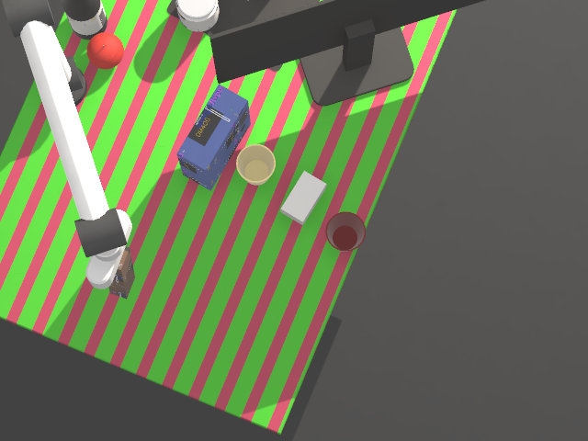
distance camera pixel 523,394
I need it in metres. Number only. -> 5.13
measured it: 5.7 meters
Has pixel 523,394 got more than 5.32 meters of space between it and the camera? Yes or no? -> Yes.
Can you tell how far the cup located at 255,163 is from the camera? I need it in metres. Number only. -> 4.92
